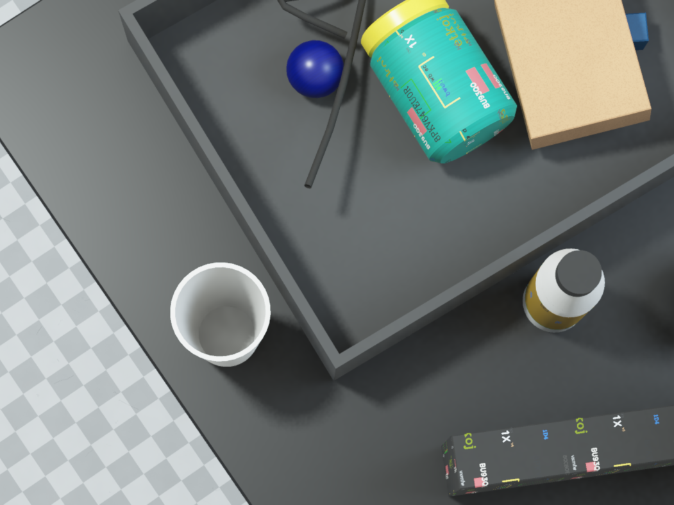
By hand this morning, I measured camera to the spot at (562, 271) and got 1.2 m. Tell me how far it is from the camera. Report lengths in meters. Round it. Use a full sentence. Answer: The depth of the spot at (562, 271) is 1.2 m.
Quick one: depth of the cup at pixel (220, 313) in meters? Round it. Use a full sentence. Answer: The cup at pixel (220, 313) has a depth from the camera of 1.3 m.
